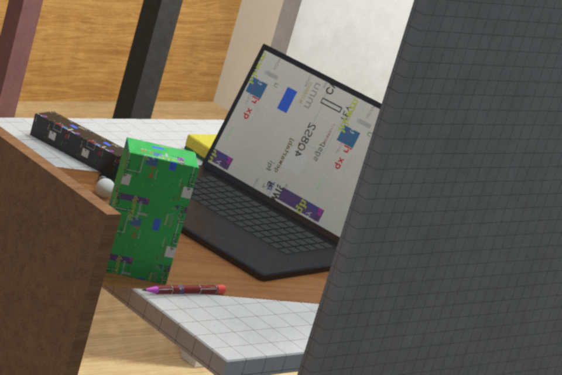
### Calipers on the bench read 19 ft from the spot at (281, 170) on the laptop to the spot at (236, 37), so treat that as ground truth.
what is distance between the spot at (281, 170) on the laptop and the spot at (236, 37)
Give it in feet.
19 ft

